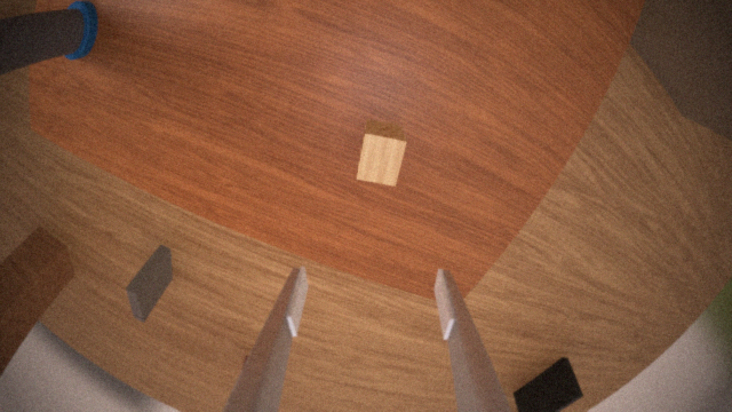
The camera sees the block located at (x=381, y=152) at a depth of 27 centimeters.
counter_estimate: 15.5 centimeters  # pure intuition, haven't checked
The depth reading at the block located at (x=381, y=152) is 27 centimeters.
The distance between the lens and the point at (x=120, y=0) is 22.2 centimeters.
